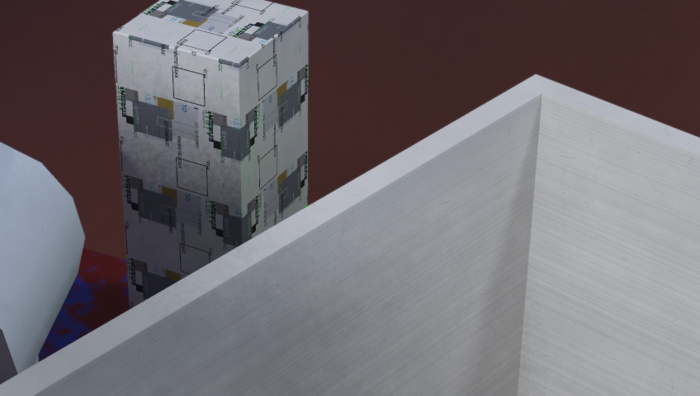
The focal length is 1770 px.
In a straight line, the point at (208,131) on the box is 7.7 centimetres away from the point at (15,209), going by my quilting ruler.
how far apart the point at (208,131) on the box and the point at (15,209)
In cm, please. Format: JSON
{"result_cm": 7.7}
